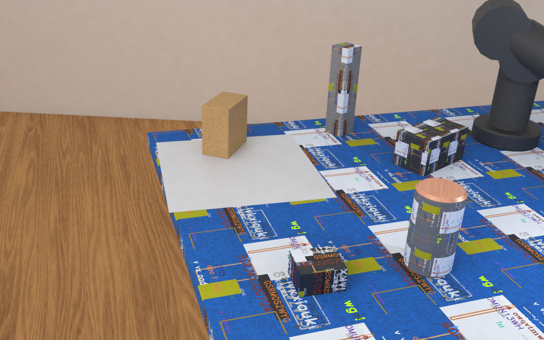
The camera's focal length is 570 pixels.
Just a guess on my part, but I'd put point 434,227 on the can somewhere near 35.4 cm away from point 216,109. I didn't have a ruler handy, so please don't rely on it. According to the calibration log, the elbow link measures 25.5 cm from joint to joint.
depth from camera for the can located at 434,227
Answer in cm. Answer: About 73.4 cm.
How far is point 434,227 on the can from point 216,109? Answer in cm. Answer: roughly 48 cm
